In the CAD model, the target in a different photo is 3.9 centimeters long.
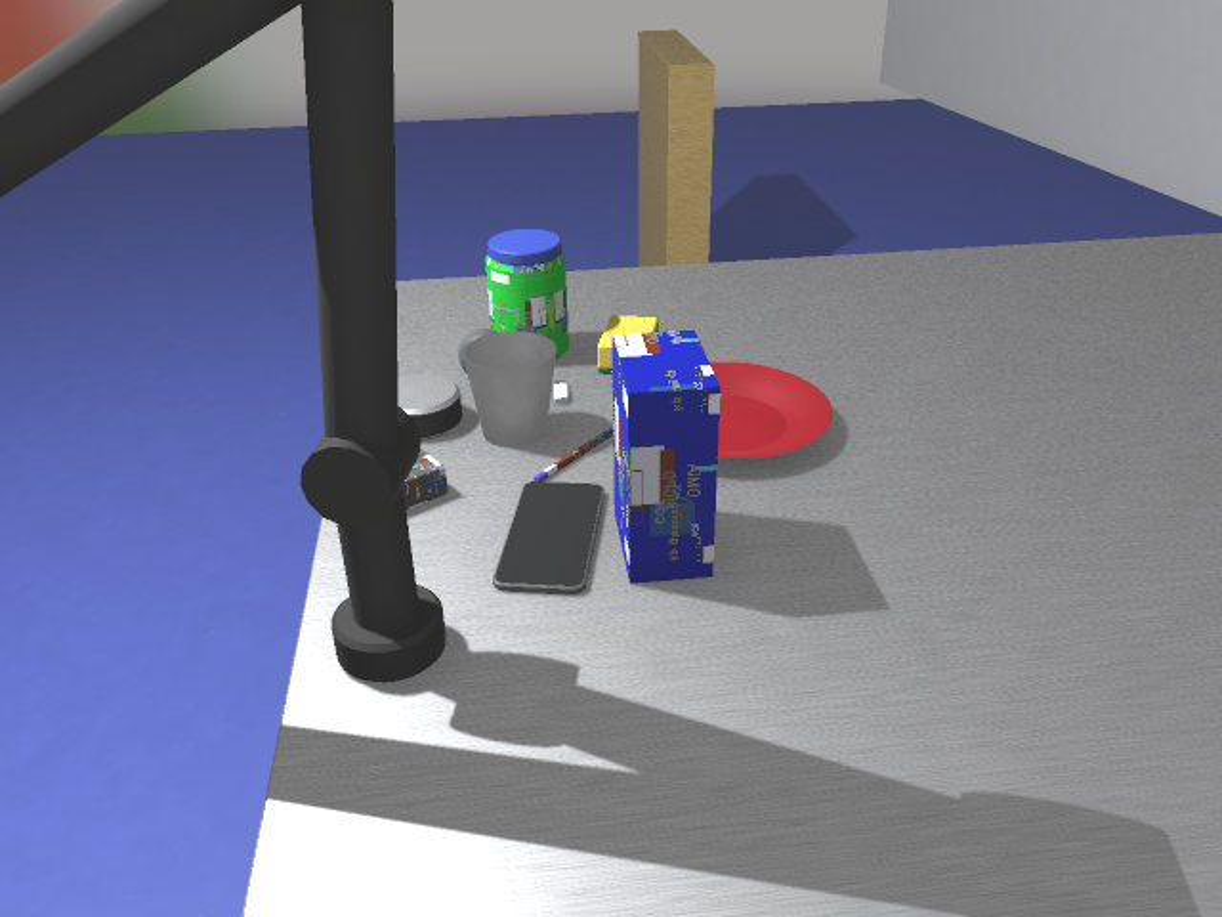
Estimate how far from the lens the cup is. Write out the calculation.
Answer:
Actual size ~ 11.6 cm
Endpoints: (508, 331), (508, 446)
Size in pixels = 446 - 331 = 115 px
Focal length ~ 1060 px
Distance = focal length * actual size / size in pixels = 1060 * 11.6 / 115 = 106.9 cm
